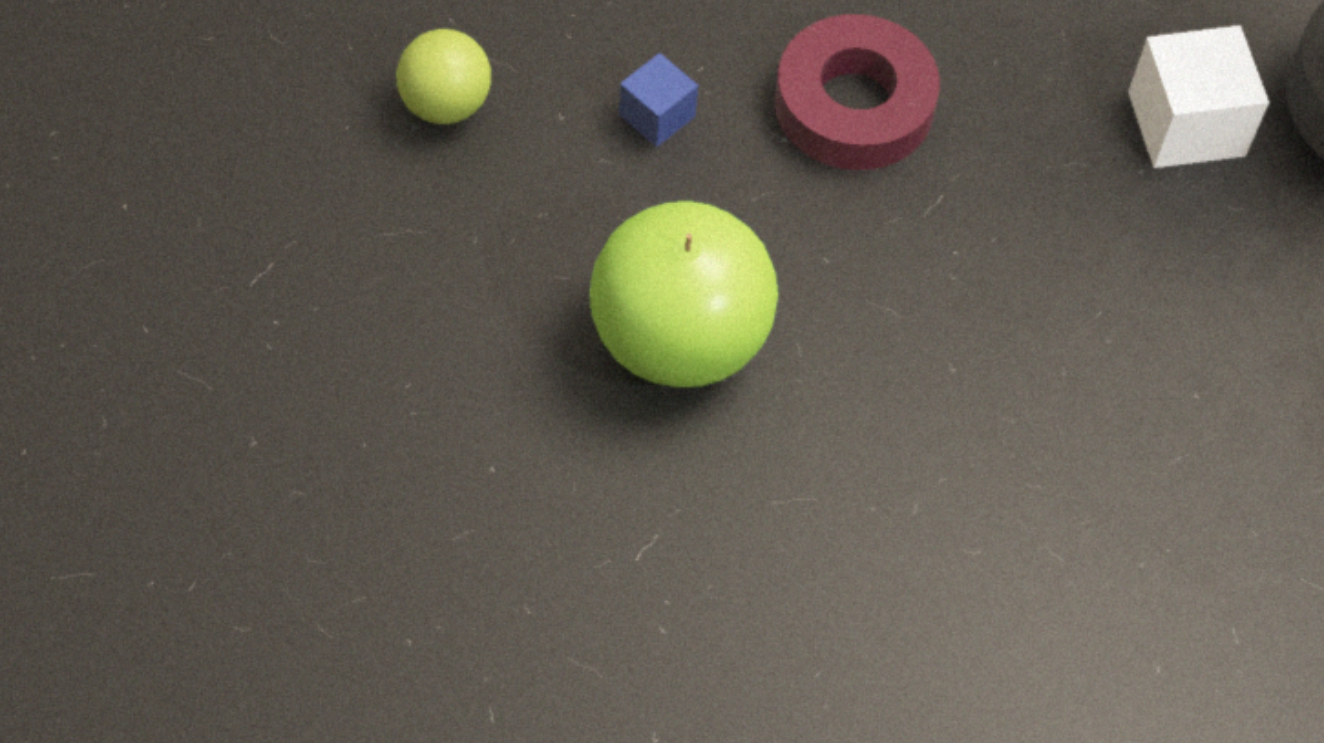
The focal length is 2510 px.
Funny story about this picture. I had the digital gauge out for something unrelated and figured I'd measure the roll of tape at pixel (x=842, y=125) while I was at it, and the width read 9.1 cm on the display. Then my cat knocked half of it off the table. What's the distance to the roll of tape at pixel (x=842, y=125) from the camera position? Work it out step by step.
True span = 9.1 cm (from the question)
Edge pixels: (779, 76), (933, 107)
Span in pixels = sqrt((933 - 779)**2 + (107 - 76)**2) = 157 px
Distance = focal length * true span / span in pixels = 2510 * 9.1 / 157 = 145.5 cm
